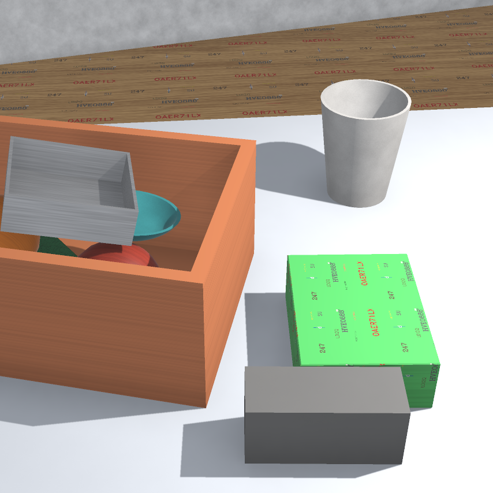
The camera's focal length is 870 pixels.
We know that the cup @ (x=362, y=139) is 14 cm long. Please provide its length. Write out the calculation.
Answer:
Real size ≈ 14.0 cm, as given
There's nothing to calculate: the length is 14.0 cm.
